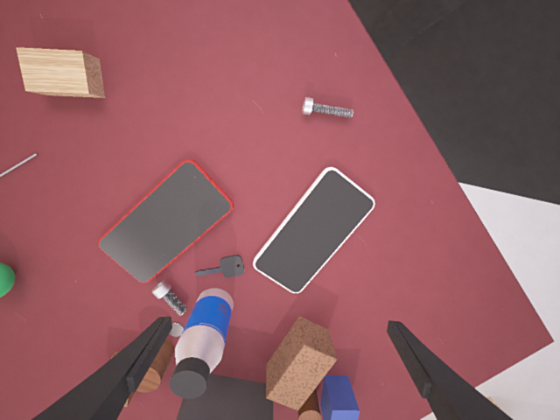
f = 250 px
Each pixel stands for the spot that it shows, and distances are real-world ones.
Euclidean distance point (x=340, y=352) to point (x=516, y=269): 57 inches
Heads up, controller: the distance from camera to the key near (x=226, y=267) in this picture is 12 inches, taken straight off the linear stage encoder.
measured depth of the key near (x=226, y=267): 12 inches
